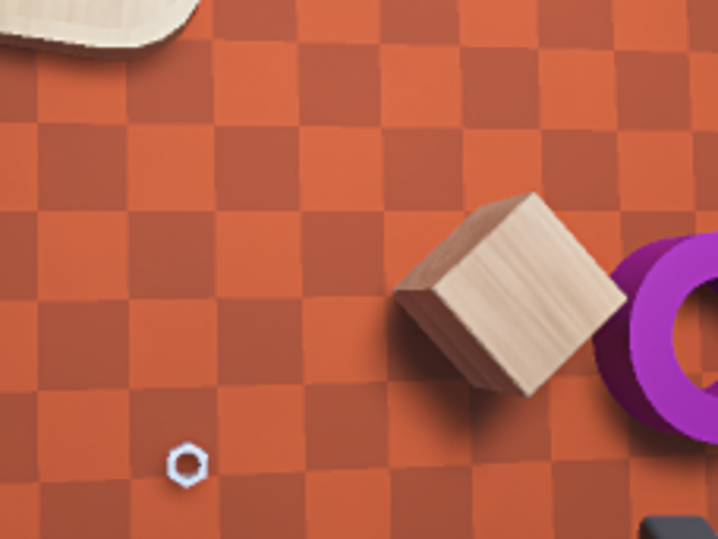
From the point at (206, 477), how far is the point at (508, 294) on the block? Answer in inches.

3.5

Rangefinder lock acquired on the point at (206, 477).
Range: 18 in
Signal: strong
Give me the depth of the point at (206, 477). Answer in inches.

18

